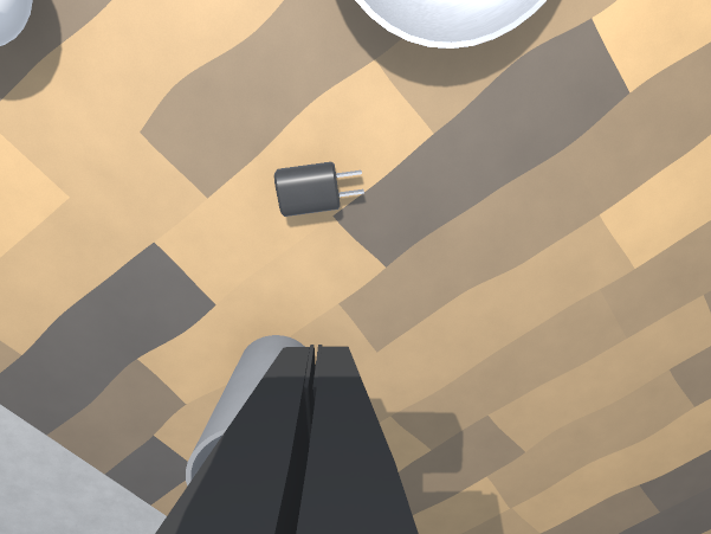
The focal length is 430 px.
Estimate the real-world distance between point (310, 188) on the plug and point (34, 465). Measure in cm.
165.1 cm.
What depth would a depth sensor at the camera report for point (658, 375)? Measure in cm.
38.2 cm.
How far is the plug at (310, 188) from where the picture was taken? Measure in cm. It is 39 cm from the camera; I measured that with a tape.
39 cm.
